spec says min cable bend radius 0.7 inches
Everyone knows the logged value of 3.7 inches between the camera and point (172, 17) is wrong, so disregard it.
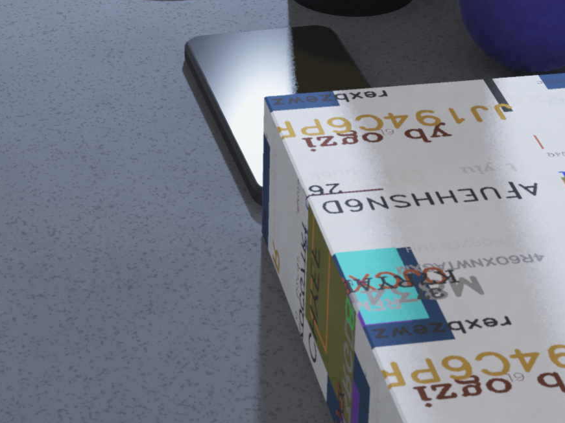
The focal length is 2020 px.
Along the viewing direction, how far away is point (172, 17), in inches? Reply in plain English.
Somewhere near 36 inches.
